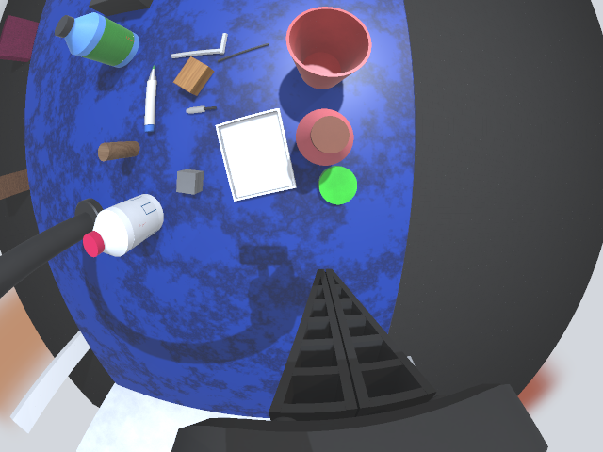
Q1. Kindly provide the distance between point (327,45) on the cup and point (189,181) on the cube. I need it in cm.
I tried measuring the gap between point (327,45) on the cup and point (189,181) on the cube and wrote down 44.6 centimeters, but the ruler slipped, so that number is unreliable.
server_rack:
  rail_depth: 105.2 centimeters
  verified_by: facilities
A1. 25.4

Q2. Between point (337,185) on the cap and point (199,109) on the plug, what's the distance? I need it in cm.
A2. 21.8

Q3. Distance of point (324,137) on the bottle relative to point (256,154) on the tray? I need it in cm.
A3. 15.6

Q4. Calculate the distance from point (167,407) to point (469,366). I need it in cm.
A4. 274.9

